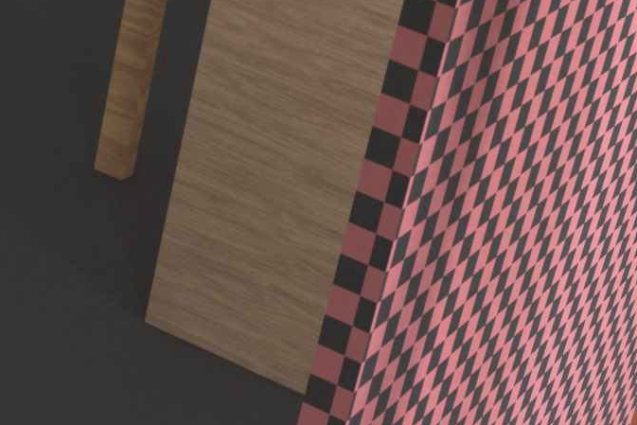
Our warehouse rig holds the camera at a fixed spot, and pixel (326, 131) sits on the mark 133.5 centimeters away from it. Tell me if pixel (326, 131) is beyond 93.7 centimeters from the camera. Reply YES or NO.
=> YES
